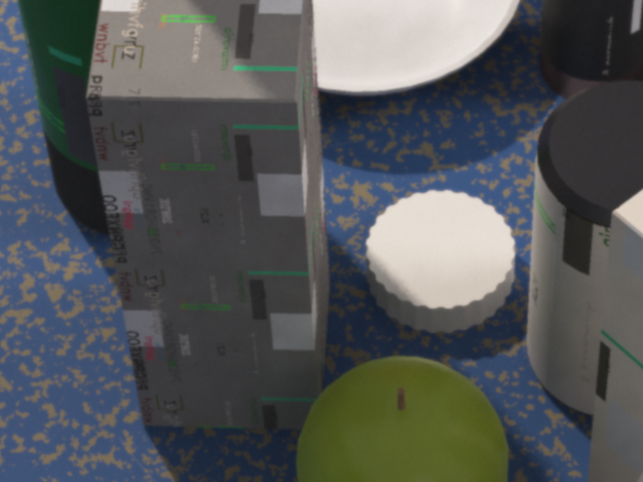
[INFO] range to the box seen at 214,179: 795mm
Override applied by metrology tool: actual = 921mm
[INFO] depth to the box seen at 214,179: 921mm
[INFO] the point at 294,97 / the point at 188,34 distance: 50mm
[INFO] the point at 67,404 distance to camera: 1068mm
